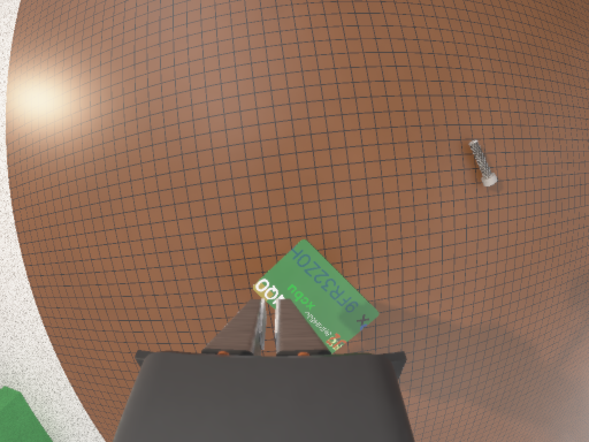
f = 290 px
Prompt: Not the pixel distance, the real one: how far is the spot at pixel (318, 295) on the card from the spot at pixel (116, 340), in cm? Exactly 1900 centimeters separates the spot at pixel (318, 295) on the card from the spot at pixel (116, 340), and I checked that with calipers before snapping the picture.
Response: 1900 centimeters can't be right. It looks like about 19 centimeters.

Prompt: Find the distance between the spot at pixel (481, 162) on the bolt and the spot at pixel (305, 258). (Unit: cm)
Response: Approx. 15.1 centimeters

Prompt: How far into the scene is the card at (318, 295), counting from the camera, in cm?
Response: Approx. 21.1 centimeters

